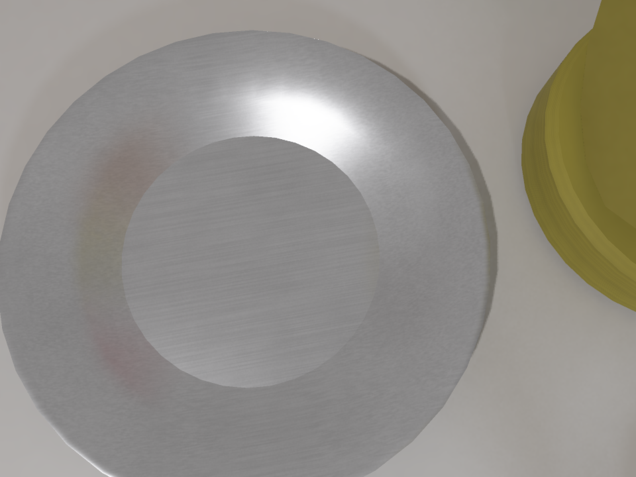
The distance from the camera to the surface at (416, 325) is 22.6 centimetres.
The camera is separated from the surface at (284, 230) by 24.5 centimetres.
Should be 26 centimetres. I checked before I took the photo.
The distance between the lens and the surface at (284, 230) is 26 centimetres.
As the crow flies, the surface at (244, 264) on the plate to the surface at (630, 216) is 15.9 centimetres.
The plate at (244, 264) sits 25.6 centimetres from the camera.
